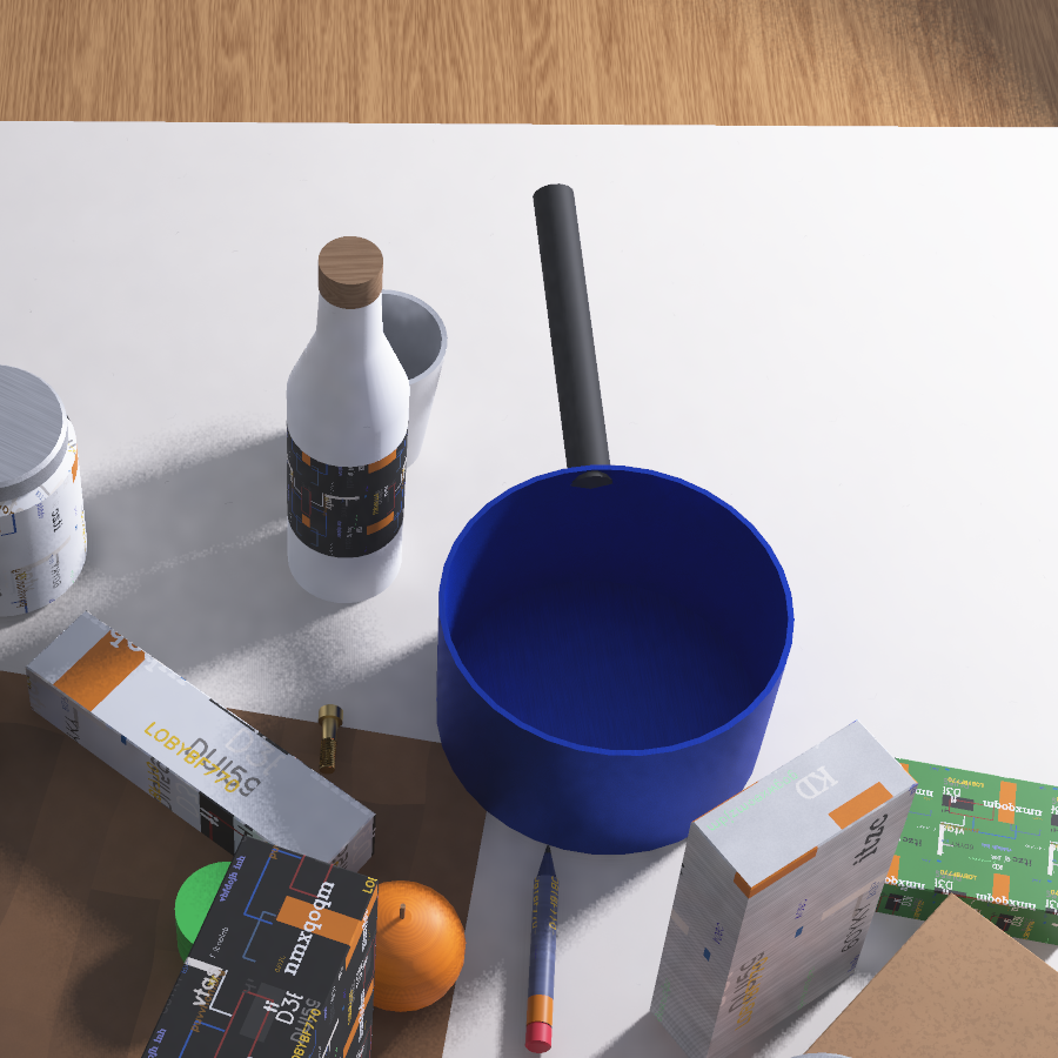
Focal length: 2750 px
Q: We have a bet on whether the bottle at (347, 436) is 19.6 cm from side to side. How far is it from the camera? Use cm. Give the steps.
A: Actual span ≈ 5.8 cm
Endpoints: (287, 419), (407, 419)
Span in pixels = 407 - 287 = 120 px
Depth = focal length × actual span / span in pixels = 2750 × 5.8 / 120 = 132.9 cm
